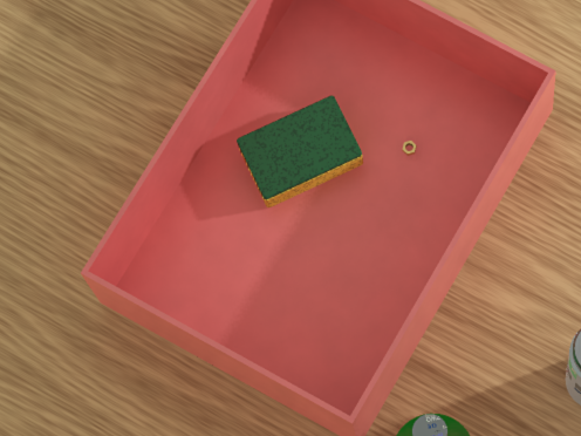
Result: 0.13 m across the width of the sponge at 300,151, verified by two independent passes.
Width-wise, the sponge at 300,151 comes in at 0.13 m.
